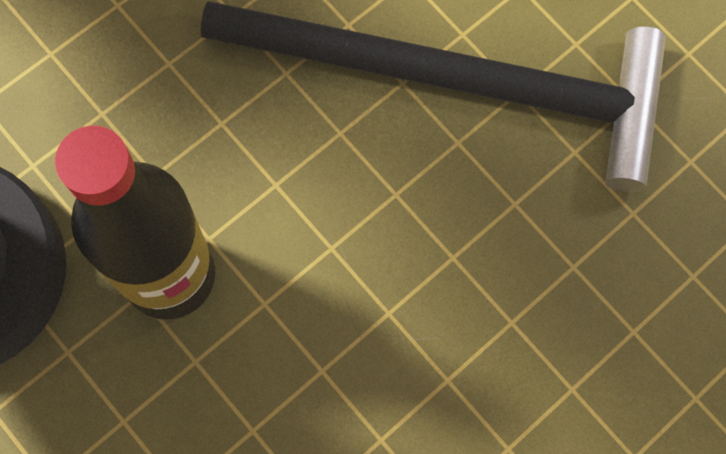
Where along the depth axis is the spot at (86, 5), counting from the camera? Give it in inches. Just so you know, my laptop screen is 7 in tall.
26 in
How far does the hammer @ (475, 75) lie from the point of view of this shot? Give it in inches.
25 in
